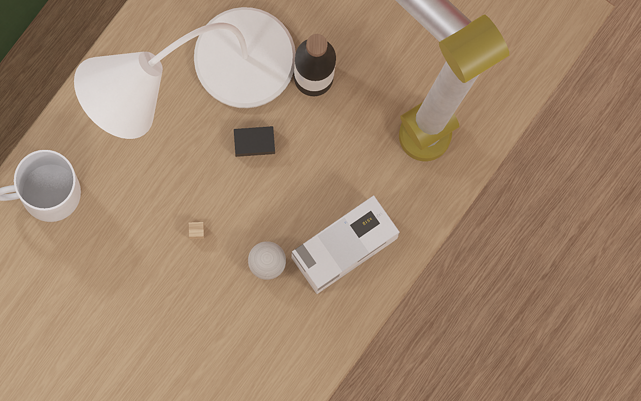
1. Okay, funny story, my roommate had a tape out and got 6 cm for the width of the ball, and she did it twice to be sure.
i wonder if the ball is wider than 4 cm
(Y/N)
Y
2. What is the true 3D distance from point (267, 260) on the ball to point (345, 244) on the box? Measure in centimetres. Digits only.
13
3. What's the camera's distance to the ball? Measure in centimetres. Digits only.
408
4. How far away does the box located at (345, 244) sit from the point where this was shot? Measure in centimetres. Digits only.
407
